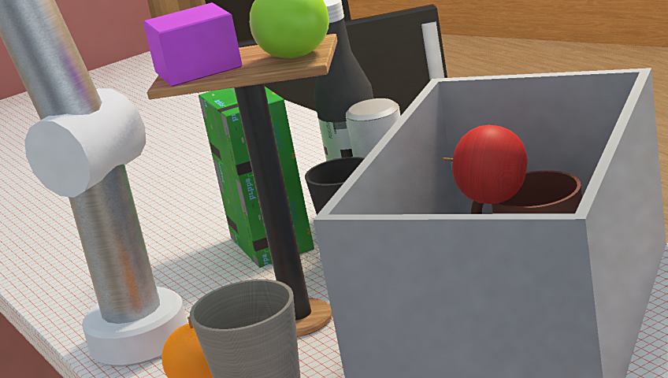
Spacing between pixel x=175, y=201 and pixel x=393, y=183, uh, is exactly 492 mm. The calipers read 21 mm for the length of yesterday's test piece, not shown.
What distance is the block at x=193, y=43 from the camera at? 1058 mm
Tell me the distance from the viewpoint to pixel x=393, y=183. 1096 mm
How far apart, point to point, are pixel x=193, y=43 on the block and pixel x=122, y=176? 153 mm
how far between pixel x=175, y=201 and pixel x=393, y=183 492 mm
